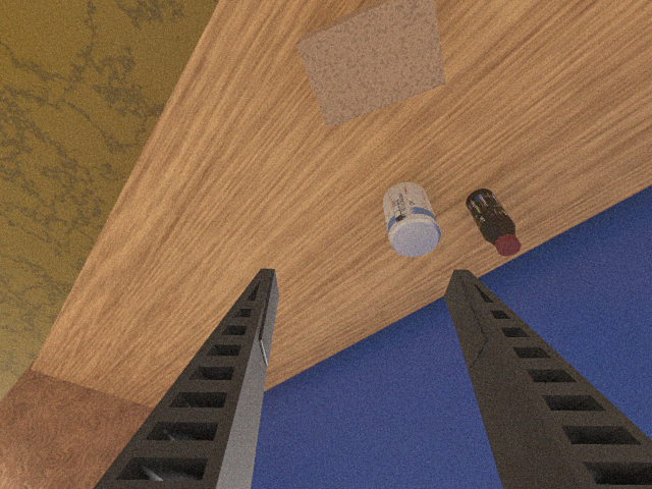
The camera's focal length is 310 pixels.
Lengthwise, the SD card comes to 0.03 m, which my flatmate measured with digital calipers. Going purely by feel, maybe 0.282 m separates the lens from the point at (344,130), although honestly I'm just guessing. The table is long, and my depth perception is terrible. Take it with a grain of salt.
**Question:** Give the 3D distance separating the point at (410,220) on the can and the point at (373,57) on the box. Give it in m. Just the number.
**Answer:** 0.206

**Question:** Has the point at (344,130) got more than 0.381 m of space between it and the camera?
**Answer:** yep

